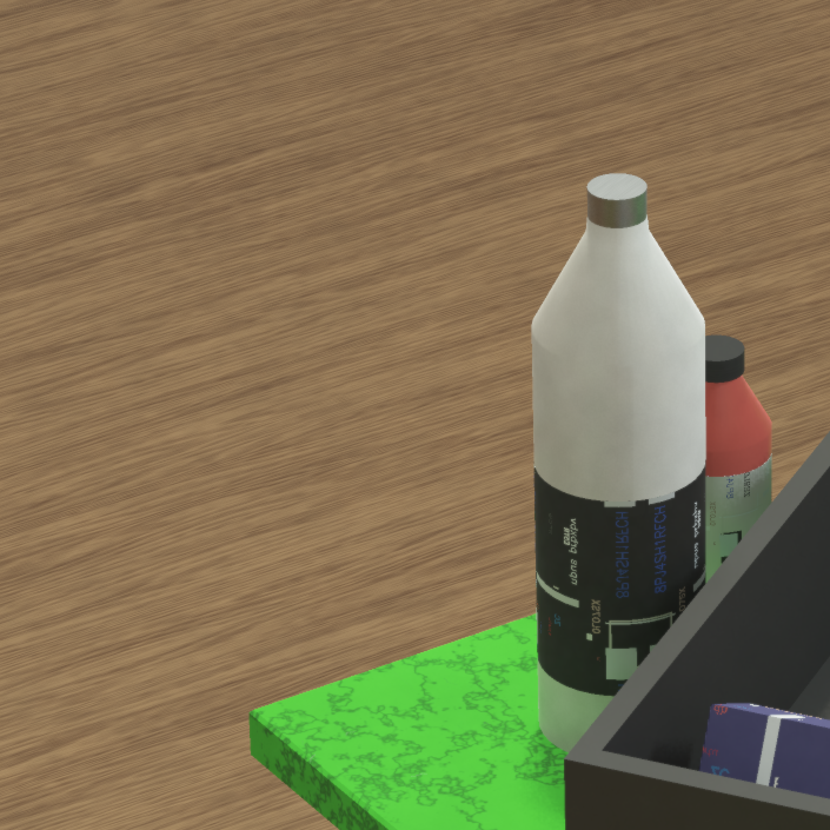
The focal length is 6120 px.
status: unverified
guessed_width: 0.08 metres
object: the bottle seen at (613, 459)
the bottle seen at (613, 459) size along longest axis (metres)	0.27
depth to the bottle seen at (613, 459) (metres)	3.09
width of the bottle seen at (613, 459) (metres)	0.09
